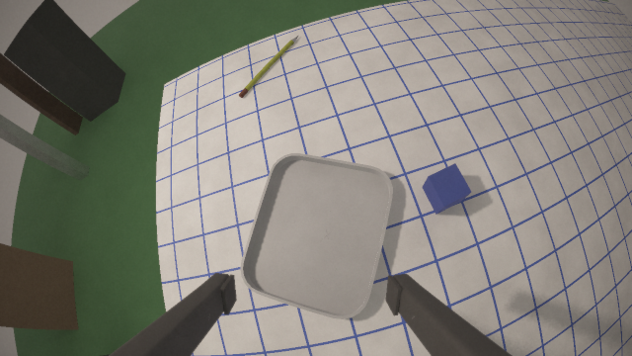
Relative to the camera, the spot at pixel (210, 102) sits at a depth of 34.9 cm.
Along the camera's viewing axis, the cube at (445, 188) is 21.5 cm out.
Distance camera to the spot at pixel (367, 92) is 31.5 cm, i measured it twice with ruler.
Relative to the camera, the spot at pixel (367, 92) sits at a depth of 31.5 cm.
